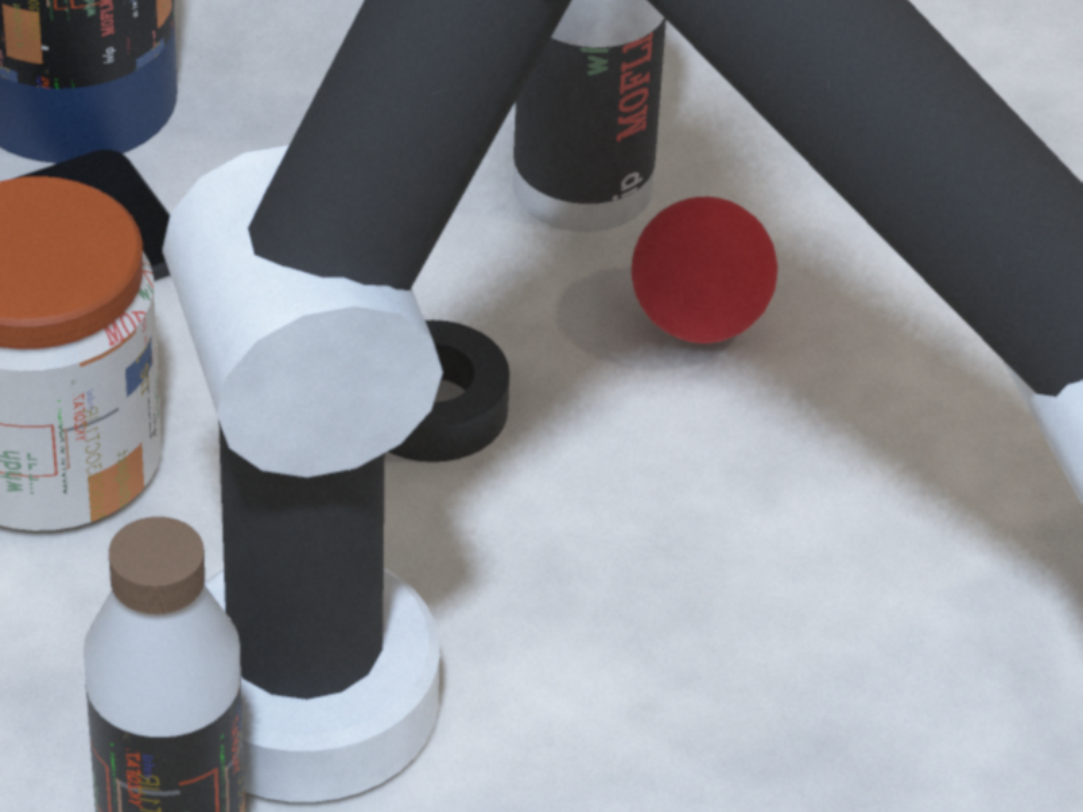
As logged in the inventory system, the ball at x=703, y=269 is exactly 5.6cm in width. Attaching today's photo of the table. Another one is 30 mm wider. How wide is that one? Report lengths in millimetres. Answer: Going by the figure you gave, it's 86 mm.
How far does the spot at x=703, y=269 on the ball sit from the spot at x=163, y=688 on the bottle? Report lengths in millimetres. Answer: It comes to 332 mm.
